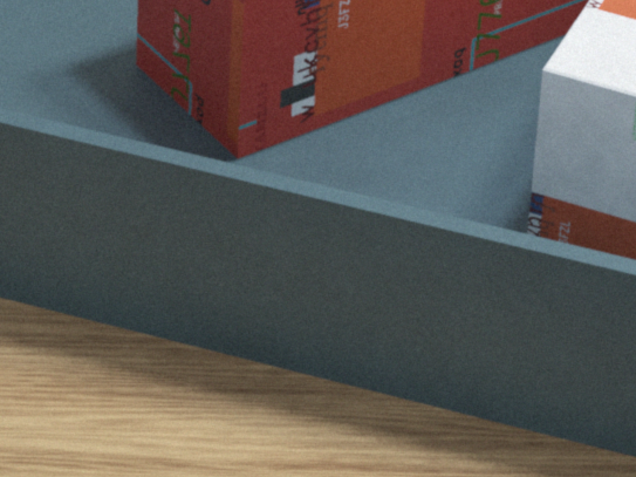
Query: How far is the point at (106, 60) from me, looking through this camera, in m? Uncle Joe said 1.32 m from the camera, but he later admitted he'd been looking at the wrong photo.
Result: 1.65
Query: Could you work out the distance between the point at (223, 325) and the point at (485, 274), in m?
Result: 0.1
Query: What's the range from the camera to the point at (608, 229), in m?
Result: 1.55
